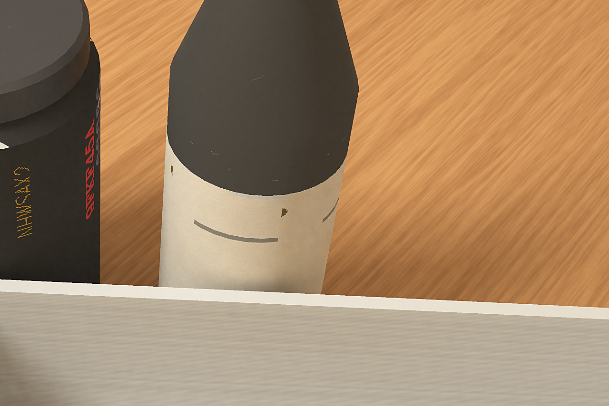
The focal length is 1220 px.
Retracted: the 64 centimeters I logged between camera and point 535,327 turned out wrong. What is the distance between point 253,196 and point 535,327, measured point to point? Around 11 centimeters.
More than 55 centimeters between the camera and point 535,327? No.
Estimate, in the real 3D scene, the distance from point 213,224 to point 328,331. Around 5.6 centimeters.
